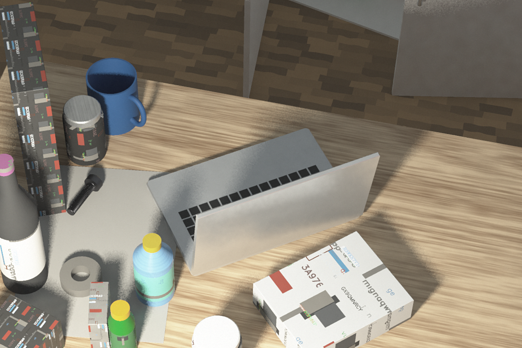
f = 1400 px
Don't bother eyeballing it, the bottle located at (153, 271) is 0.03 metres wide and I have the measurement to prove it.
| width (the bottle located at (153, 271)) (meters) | 0.03 |
